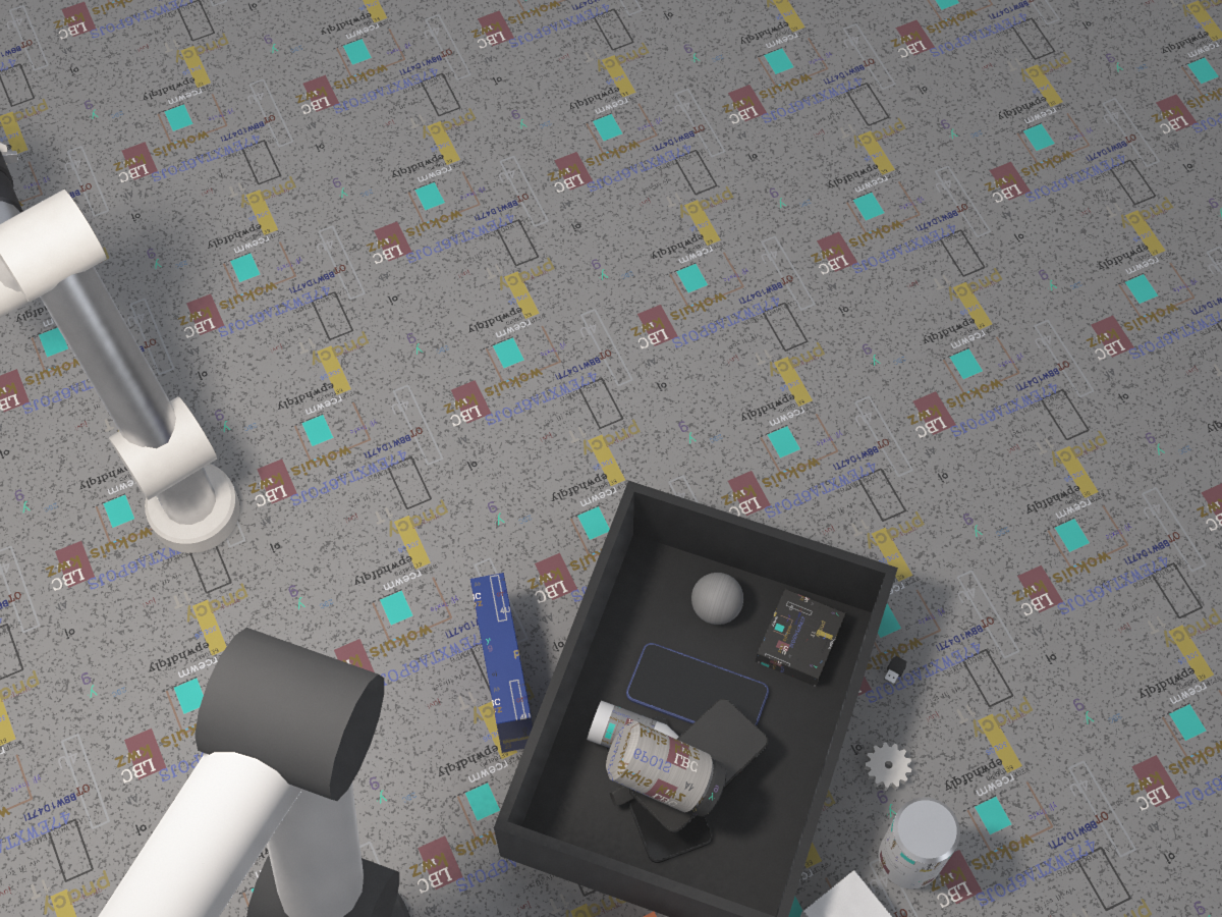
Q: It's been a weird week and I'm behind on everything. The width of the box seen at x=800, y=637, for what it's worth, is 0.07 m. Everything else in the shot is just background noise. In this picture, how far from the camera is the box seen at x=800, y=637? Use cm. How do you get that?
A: Actual span = 7.0 cm (your figure)
Opposite edges: (769, 624), (831, 650)
Span in the image = sqrt((831 - 769)^2 + (650 - 624)^2) = 67 px
Focal length ≈ 1880 px
Distance = focal length * actual span / span in the image = 1880 * 7.0 / 67 = 196.4 cm
